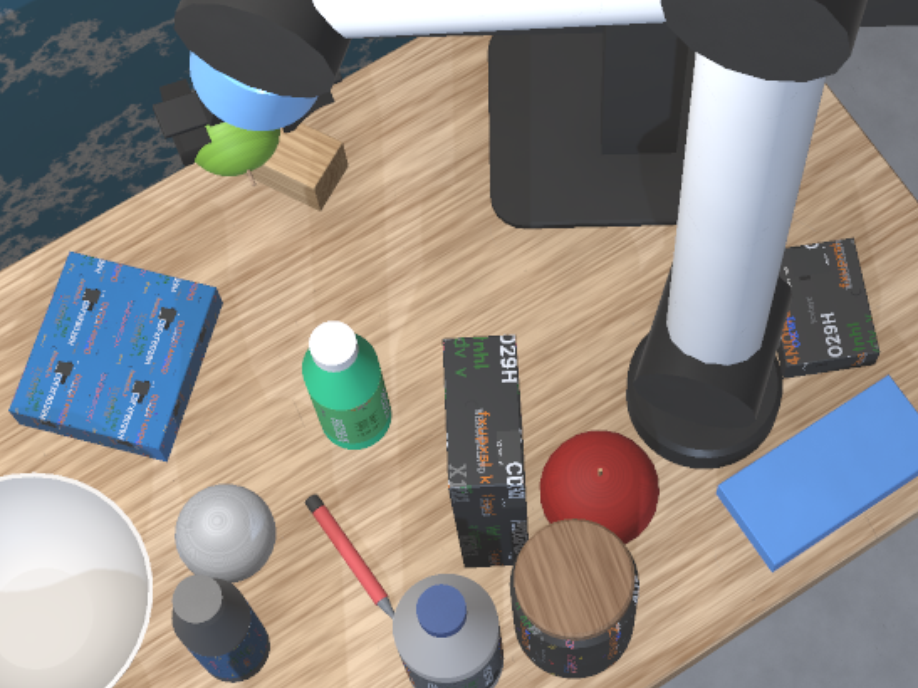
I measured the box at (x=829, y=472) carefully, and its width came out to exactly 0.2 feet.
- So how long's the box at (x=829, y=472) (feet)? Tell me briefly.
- 0.4 feet.
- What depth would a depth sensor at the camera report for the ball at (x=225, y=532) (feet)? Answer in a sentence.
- That's 3.7 feet.
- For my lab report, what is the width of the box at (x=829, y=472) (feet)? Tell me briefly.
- 0.2 feet wide.
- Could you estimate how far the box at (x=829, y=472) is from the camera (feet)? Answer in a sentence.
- It's 3.9 feet away.
